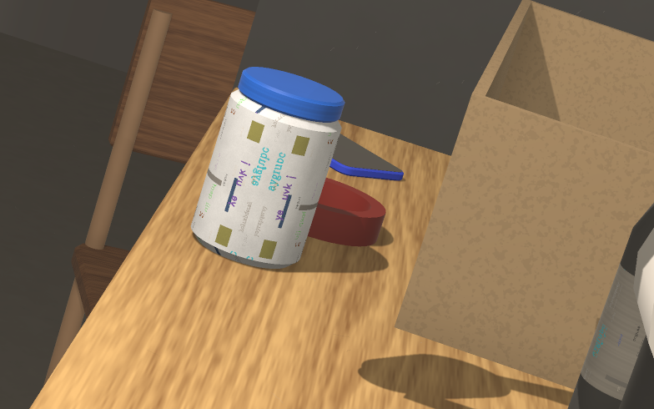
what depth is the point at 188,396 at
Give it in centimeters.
110.7 centimeters
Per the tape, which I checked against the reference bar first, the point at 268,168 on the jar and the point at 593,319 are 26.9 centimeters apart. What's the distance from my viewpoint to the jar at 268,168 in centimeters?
149 centimeters
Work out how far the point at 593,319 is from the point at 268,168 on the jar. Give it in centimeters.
26.9 centimeters
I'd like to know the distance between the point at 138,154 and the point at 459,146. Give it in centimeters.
440.5 centimeters
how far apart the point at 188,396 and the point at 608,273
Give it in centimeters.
37.7 centimeters
